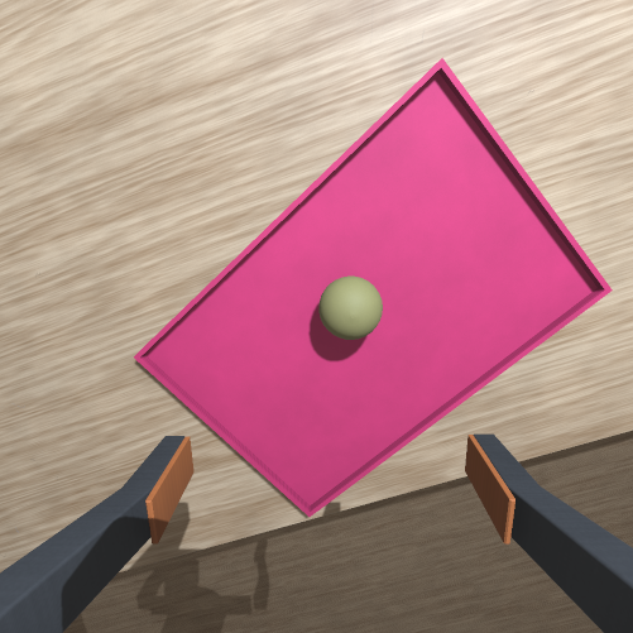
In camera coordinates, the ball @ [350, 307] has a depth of 25 centimetres.
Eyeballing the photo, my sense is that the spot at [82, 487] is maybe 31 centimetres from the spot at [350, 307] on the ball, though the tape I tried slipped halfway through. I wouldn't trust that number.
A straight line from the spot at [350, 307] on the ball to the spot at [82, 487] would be 28 centimetres long.
